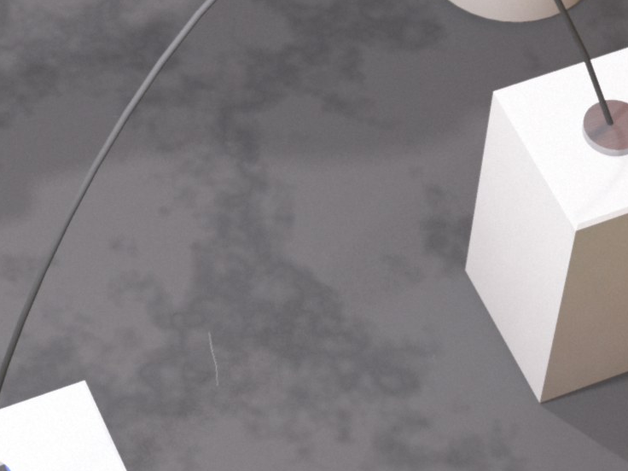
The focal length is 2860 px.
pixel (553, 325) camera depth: 1.3 meters
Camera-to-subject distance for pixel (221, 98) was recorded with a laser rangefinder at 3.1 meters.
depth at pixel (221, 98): 3.1 meters
